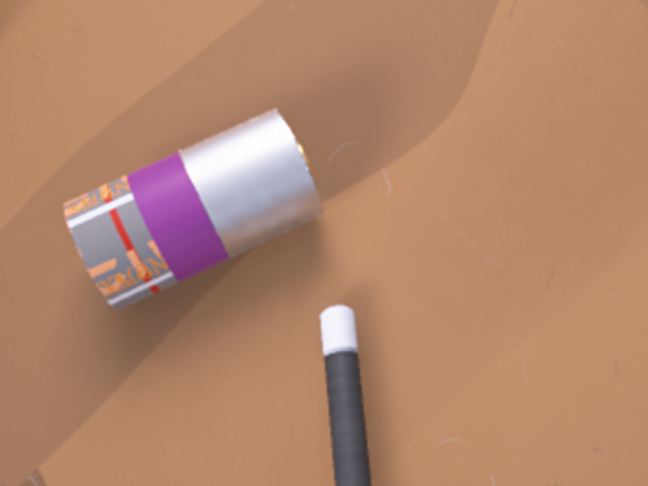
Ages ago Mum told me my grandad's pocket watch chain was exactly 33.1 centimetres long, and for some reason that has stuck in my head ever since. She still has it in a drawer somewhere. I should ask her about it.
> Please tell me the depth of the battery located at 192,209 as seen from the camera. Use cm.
about 19.6 centimetres
